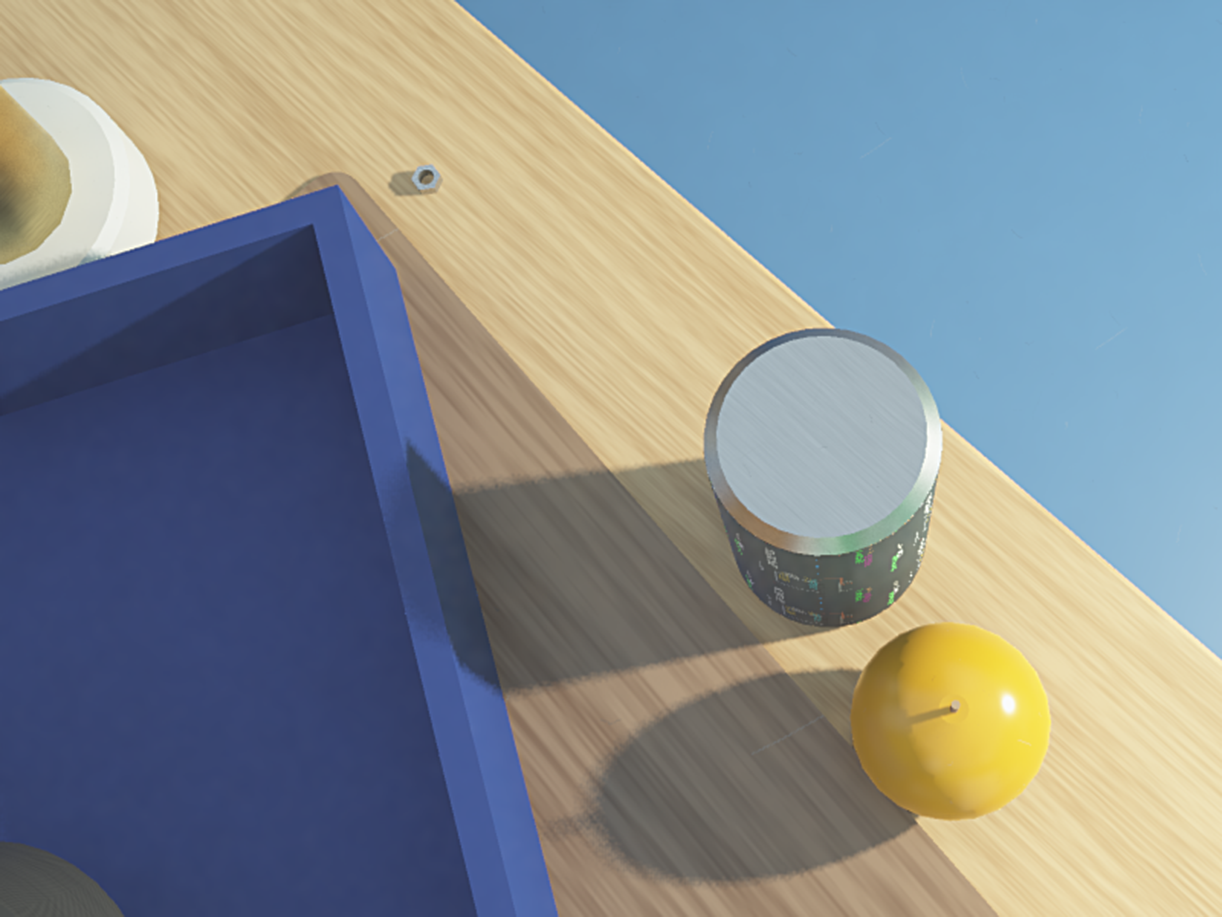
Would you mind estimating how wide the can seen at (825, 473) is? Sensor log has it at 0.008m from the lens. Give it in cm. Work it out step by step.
0.008m can't be right, so I'll go by the picture.
Depth ≈ 47.6 cm
Endpoints: (704, 457), (933, 495)
Size in the image = √((933 - 704)² + (495 - 457)²) = 232 px
Focal length ≈ 1720 px
Real size = depth · size in the image / focal length = 47.6 · 232 / 1720 = 6.4 cm
